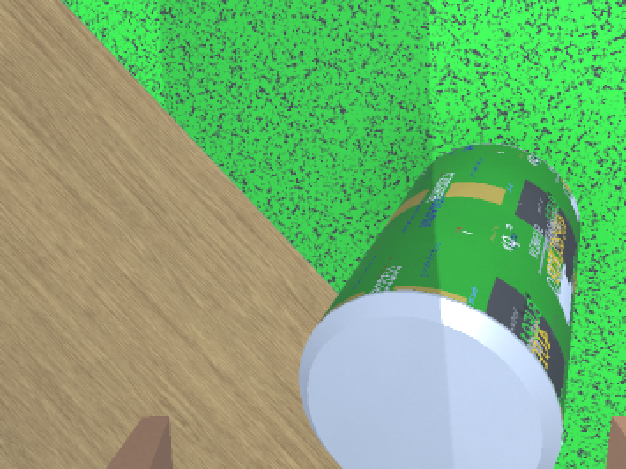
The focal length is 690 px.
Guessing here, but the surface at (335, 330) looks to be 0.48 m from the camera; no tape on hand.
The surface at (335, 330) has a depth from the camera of 0.17 m.
